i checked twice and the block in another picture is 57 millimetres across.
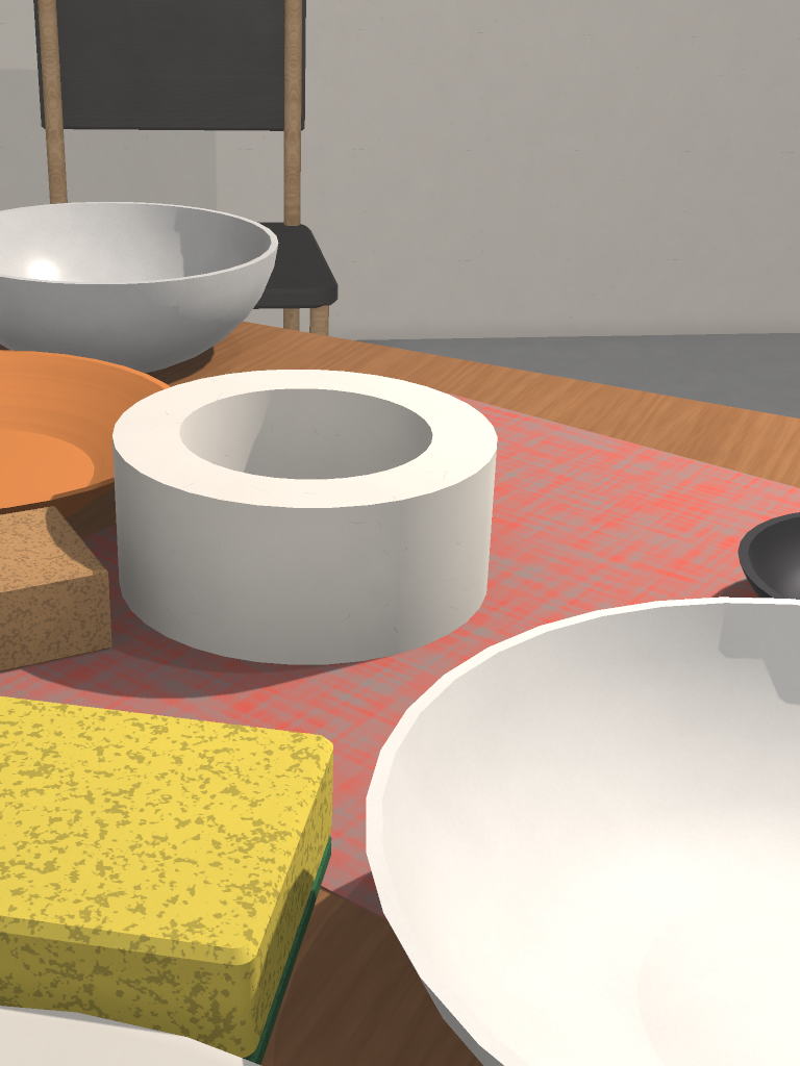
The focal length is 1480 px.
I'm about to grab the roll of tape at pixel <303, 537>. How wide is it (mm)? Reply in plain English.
The roll of tape at pixel <303, 537> measures 110 millimetres across.
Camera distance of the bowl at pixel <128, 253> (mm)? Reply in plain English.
The distance between the lens and the bowl at pixel <128, 253> is 704 millimetres.
